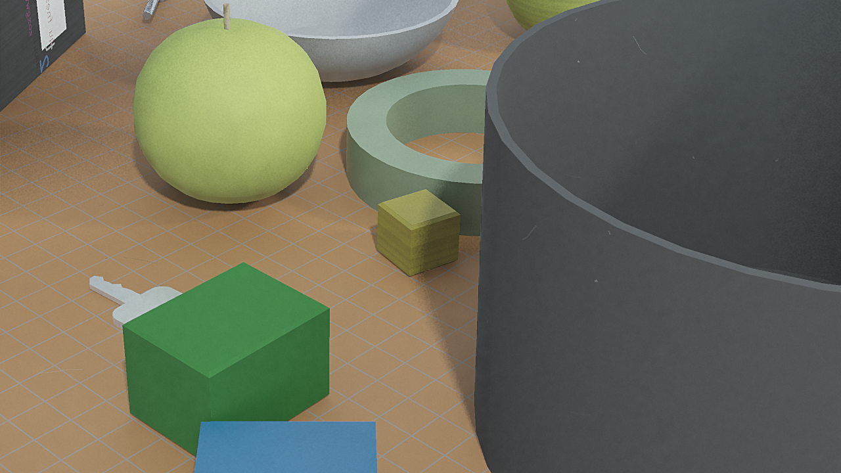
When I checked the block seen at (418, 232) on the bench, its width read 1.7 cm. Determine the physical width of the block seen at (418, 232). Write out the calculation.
Physical size = 1.7 cm (as stated)
There's nothing to calculate: the width is 1.7 cm.
